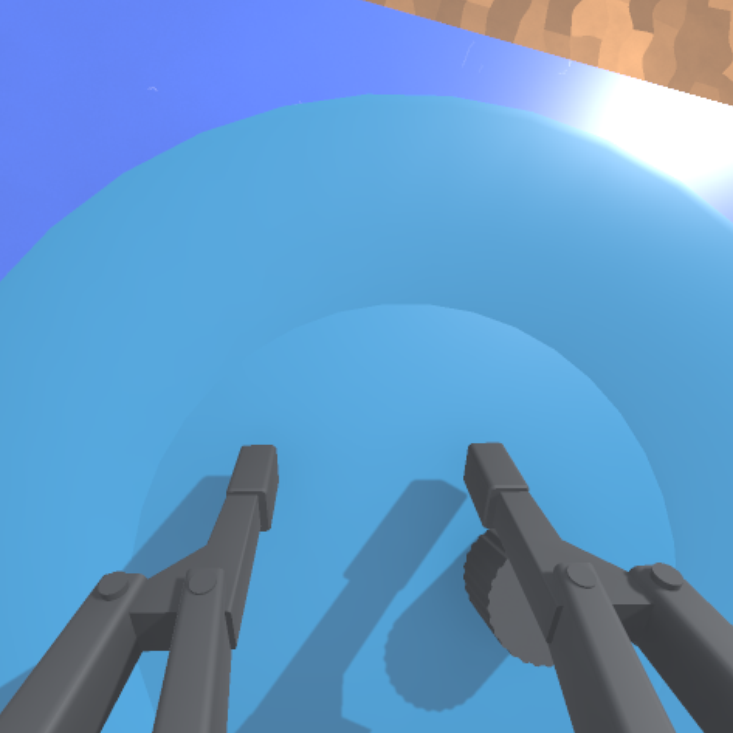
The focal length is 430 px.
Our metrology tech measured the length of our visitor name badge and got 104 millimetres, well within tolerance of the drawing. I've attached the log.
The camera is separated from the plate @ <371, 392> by 123 millimetres.
